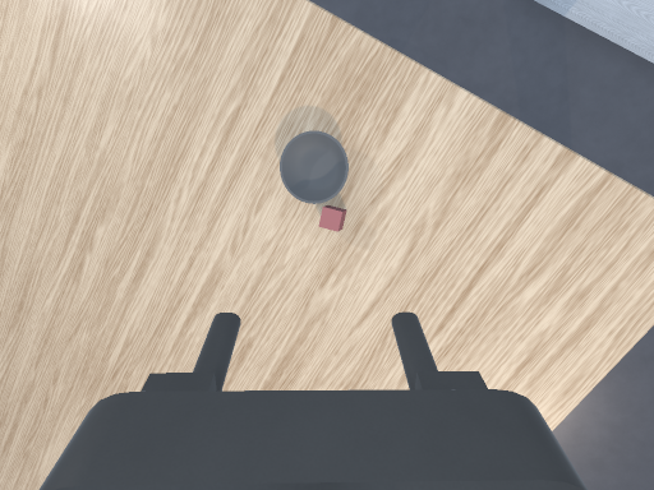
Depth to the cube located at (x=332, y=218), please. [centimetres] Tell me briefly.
46 centimetres or so.
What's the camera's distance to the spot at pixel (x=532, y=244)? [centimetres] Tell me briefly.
That's 43.3 centimetres.
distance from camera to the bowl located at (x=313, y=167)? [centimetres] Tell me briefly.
Close to 47.6 centimetres.
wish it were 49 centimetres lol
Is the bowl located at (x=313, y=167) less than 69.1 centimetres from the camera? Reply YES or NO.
YES
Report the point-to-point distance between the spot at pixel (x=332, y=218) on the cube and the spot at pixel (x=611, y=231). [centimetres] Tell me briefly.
roughly 28.7 centimetres
